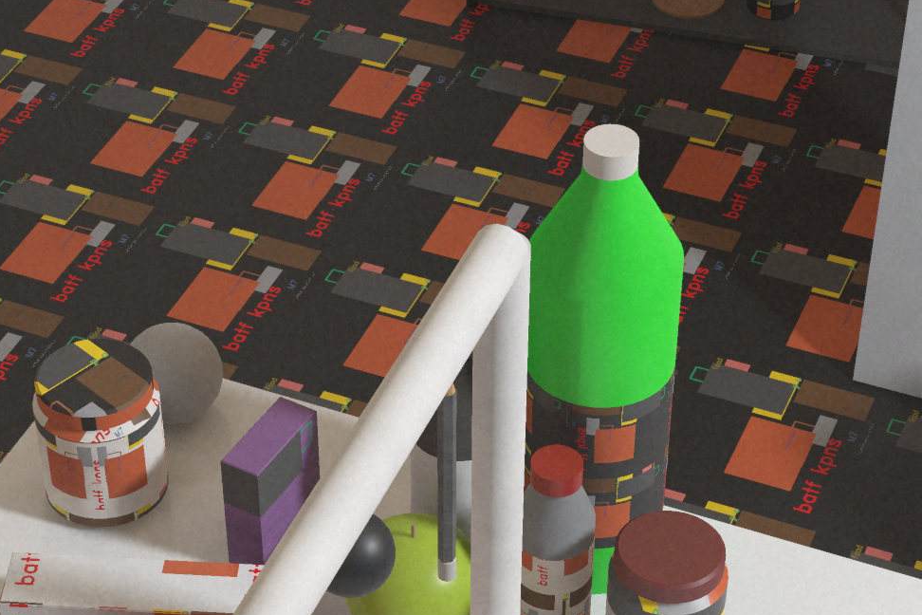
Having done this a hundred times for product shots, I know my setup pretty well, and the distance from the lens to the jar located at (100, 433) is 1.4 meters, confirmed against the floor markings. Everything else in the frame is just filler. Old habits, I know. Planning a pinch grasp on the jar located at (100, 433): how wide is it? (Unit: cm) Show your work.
Distance from the camera = 140.0 cm (given)
Endpoints: (38, 441), (162, 423)
Size in pixels = √((162 - 38)² + (441 - 423)²) = 125 px
Focal length ≈ 2490 px
True size = distance from the camera × size in pixels / focal length = 140.0 × 125 / 2490 = 7.0 cm
